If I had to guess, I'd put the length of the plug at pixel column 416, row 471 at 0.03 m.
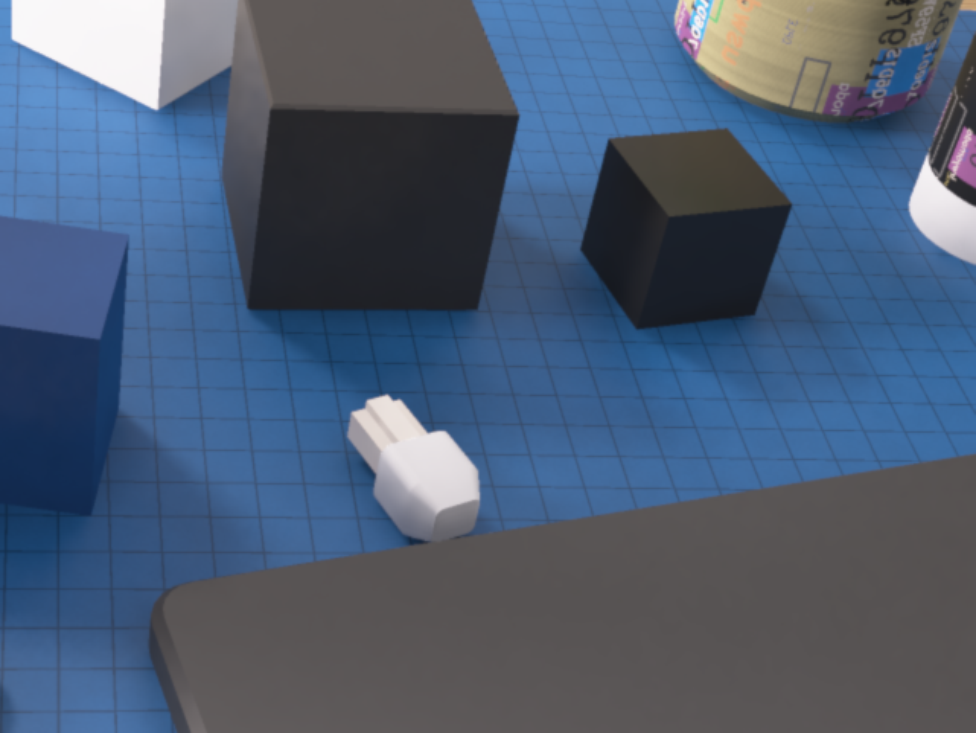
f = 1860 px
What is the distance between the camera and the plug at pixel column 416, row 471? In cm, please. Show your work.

Actual span ≈ 3.4 cm
Opposite edges: (367, 404), (464, 534)
Span in the image = √((464 − 367)² + (534 − 404)²) = 162 px
Distance from the camera = focal length × actual span / span in the image = 1860 × 3.4 / 162 = 39.0 cm
